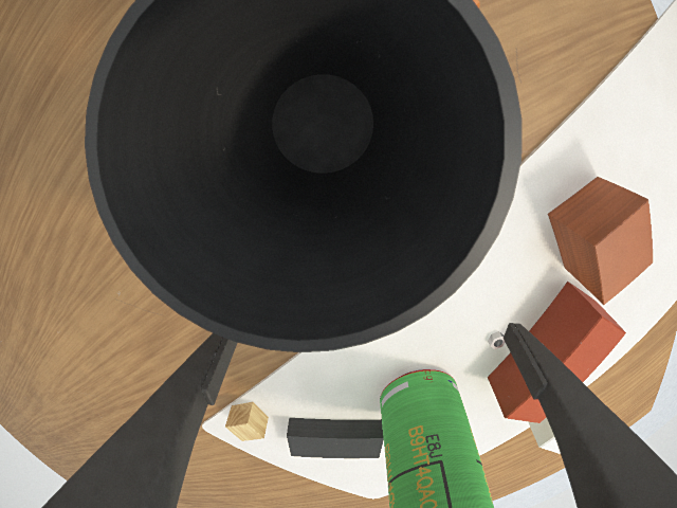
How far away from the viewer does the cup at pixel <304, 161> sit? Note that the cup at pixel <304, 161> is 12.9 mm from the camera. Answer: Roughly 12.9 cm. The 12.9 mm figure must have the wrong number or unit.
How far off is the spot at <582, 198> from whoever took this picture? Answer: It's roughly 12.6 cm from the lens.
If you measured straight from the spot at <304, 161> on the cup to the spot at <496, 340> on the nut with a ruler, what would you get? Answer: That's roughly 14.8 cm.
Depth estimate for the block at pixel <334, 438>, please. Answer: It's 19.5 cm away.
